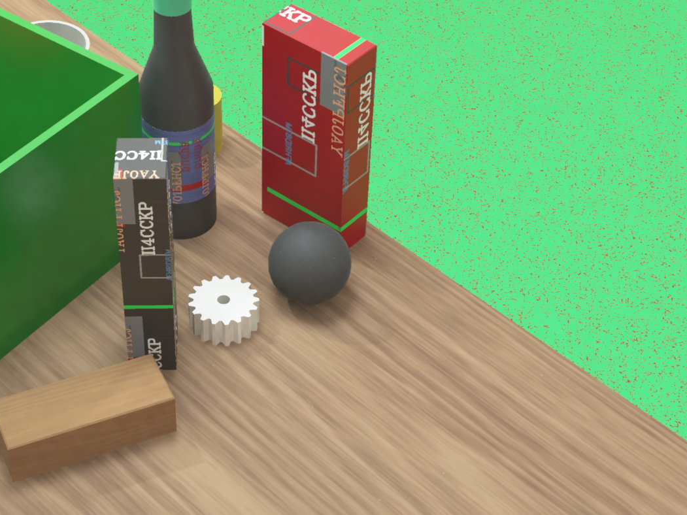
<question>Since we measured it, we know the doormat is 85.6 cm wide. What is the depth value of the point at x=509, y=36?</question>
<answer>293.7 cm</answer>
